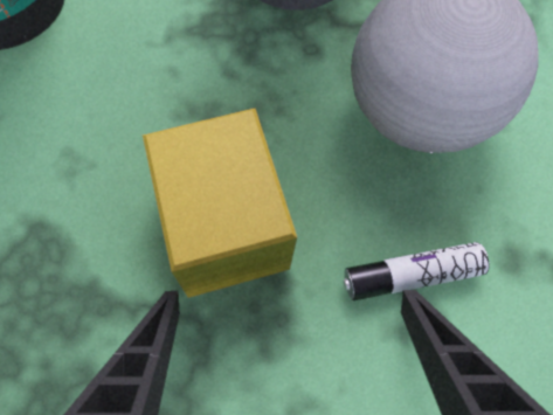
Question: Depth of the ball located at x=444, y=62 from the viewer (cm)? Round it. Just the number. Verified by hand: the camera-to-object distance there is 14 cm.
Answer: 14

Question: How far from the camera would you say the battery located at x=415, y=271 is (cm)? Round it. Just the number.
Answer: 16

